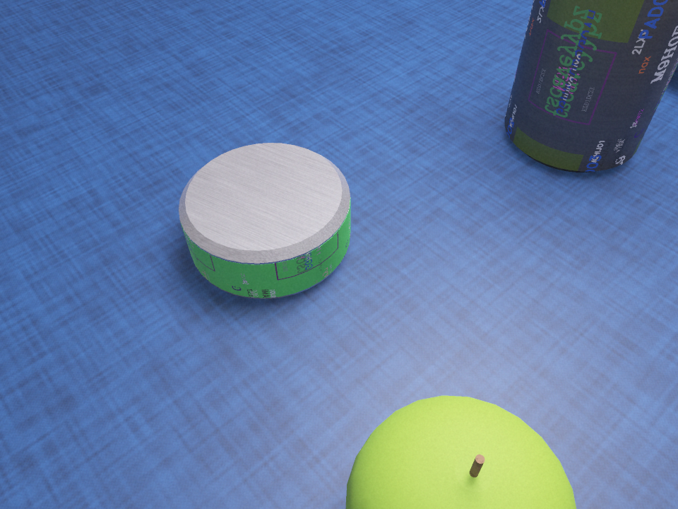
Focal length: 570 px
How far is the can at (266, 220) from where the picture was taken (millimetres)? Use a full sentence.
Measured from the camera, the can at (266, 220) is 269 mm away.
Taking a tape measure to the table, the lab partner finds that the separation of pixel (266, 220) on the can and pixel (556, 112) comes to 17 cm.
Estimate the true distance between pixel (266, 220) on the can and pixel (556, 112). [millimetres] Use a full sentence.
The direct distance between pixel (266, 220) on the can and pixel (556, 112) works out to 170 mm.
